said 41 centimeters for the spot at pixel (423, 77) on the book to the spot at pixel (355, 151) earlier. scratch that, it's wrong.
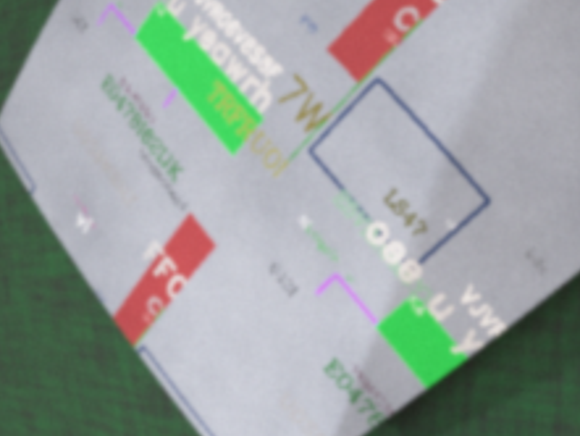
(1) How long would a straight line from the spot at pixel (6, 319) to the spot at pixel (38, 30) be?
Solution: around 9.7 centimeters
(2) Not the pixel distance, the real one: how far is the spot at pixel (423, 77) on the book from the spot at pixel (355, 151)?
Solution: around 1.8 centimeters
